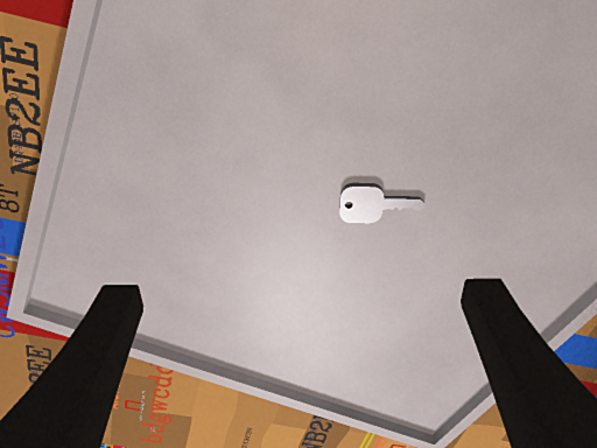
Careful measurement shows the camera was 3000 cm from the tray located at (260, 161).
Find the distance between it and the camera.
It looks closer to 23.4 cm, so I'd double-check that 3000 cm.
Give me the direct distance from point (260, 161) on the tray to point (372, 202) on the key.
around 5.7 cm
